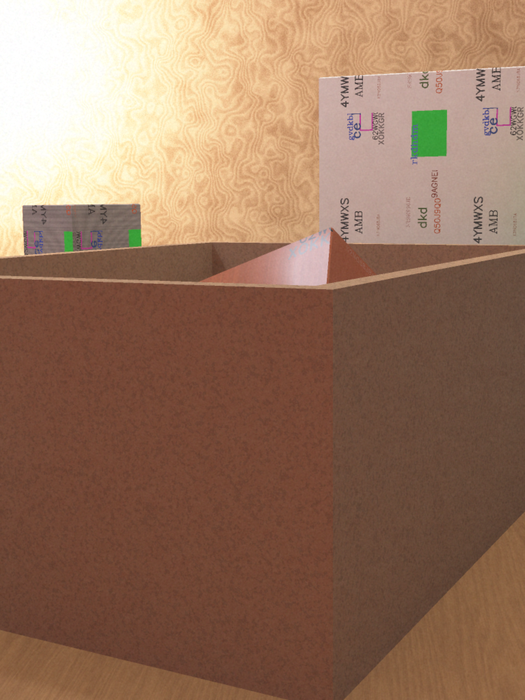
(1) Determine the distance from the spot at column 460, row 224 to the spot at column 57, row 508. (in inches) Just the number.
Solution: 19.6
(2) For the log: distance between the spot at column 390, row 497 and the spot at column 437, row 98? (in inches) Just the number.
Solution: 19.2
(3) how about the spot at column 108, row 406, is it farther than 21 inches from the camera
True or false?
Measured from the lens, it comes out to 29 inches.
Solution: True
